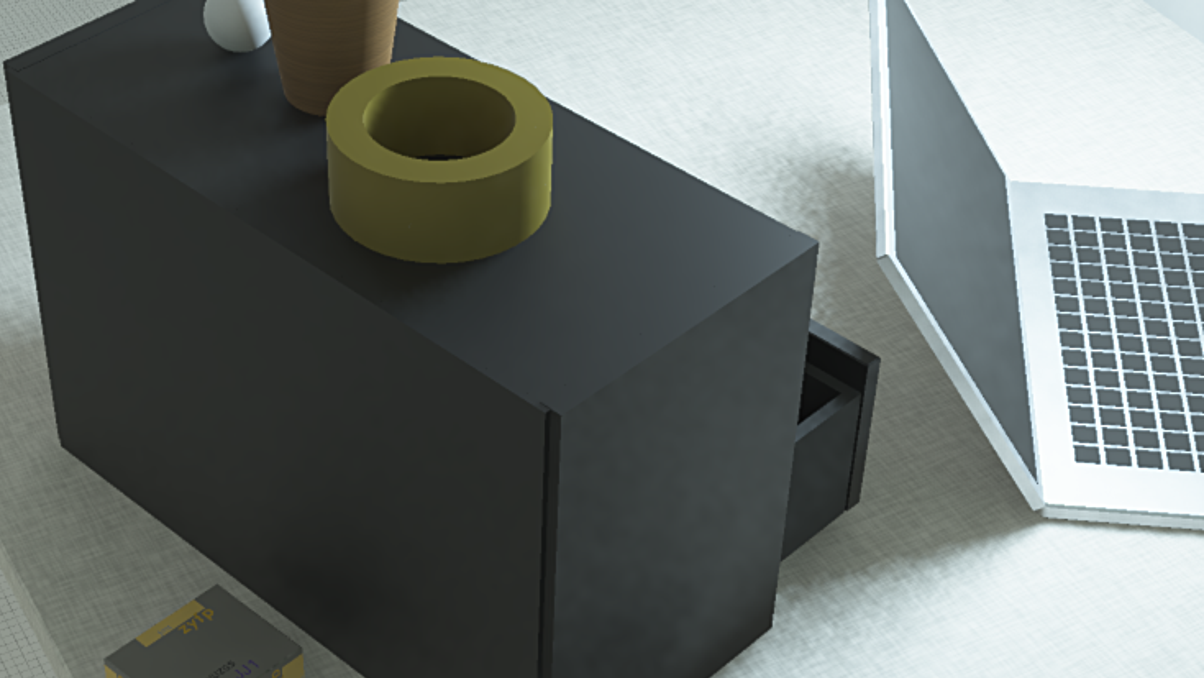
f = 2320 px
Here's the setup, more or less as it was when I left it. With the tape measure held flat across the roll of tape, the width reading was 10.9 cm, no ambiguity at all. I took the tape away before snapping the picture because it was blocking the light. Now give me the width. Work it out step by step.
True size ≈ 10.9 cm (your figure)
No estimate is needed, so the answer is 10.9 cm.
